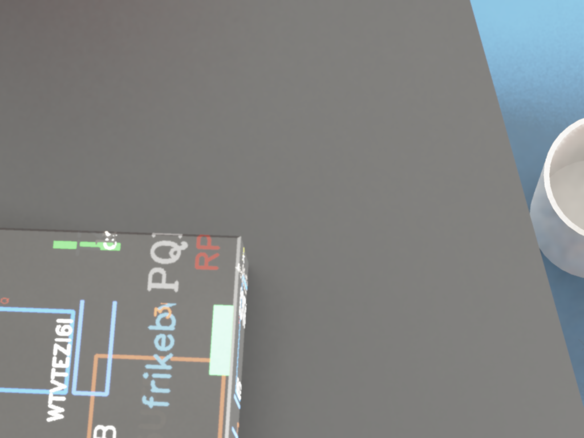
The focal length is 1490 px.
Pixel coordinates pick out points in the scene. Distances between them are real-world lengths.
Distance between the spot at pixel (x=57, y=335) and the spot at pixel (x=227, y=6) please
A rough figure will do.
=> 12 cm
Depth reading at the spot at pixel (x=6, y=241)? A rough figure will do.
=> 39 cm
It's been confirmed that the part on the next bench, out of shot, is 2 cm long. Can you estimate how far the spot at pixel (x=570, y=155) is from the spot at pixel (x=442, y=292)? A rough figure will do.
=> 53 cm
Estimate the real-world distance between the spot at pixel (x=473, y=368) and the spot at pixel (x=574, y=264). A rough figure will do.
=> 51 cm
